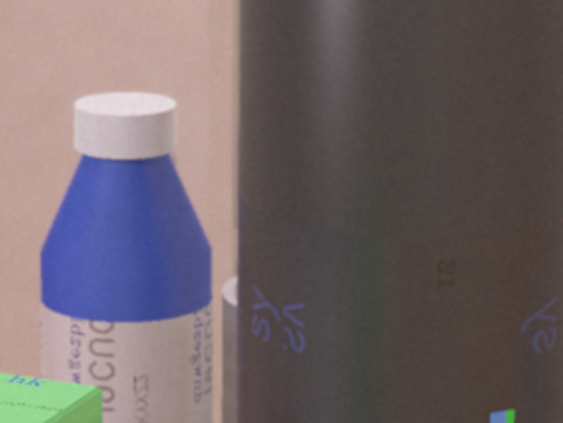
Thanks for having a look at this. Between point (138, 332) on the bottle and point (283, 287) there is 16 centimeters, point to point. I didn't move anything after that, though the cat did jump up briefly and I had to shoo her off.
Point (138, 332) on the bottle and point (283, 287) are 16 centimeters apart.
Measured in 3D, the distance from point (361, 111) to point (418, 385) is 7 centimeters.
